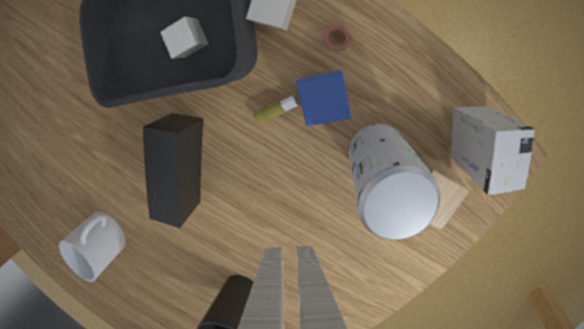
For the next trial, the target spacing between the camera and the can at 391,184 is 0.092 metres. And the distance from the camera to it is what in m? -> 0.186 metres
